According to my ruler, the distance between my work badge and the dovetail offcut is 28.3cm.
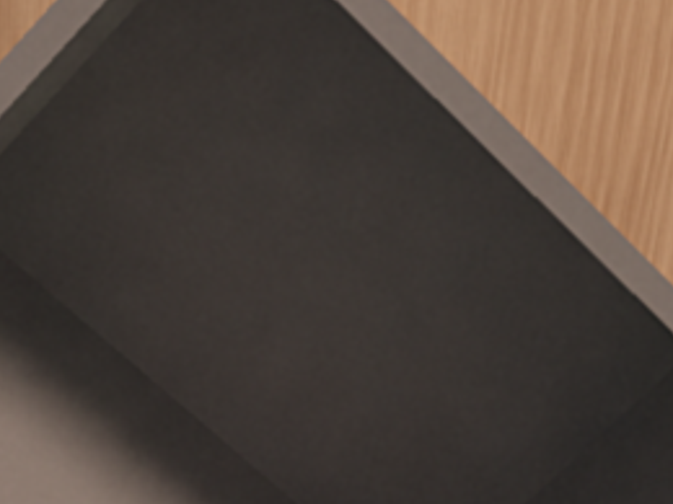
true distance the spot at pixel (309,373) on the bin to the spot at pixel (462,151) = 5.6cm.
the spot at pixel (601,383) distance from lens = 24.1cm.
